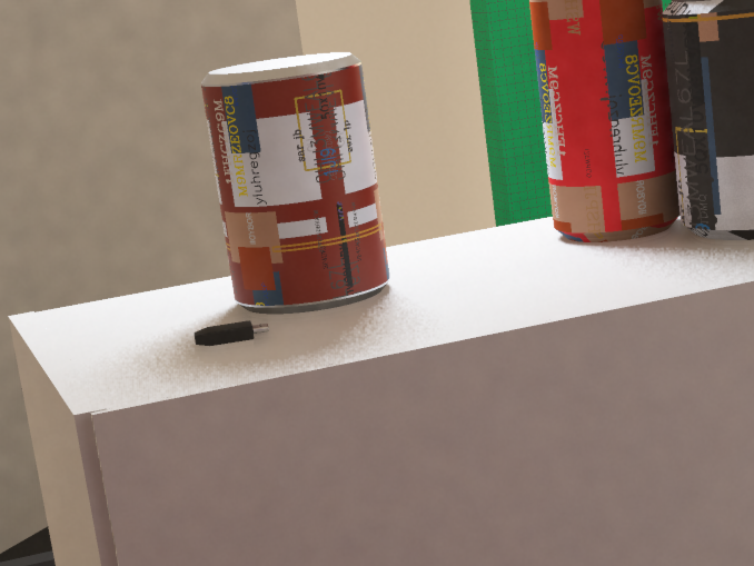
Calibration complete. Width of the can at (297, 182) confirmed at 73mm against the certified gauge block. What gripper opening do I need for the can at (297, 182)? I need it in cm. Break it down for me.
True size: about 7.3 cm (from the question)
No estimate is needed, so the answer is 7.3 cm.
